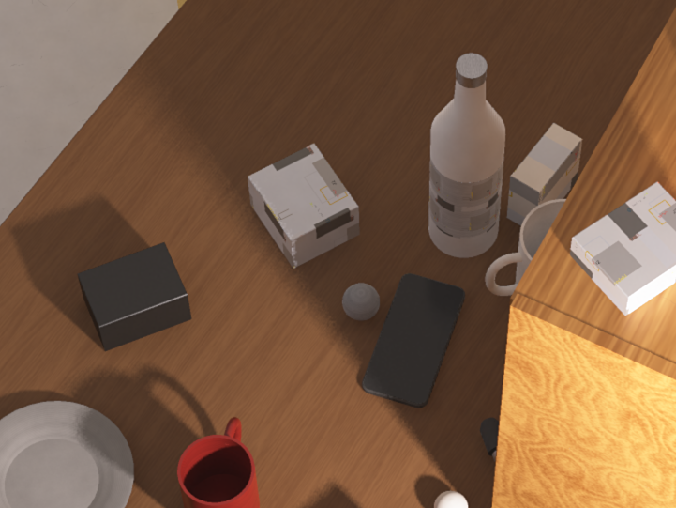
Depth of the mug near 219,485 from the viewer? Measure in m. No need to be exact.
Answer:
approximately 2.1 meters
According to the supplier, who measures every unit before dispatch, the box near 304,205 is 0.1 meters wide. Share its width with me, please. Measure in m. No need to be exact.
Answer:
0.1 meters
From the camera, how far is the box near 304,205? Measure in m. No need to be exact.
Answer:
approximately 2.4 meters
